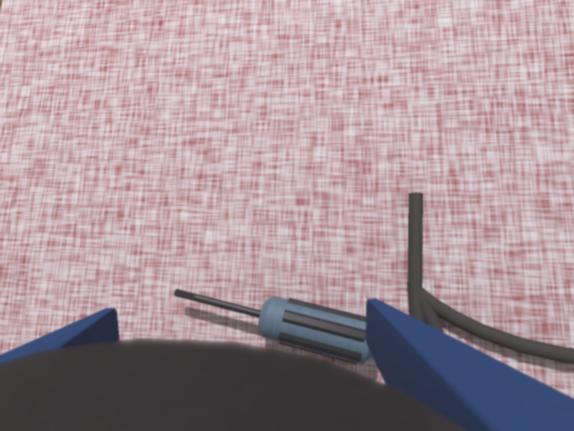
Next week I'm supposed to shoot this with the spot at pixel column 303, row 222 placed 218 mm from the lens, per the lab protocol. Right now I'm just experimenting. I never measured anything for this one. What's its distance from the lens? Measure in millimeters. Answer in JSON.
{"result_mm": 159}
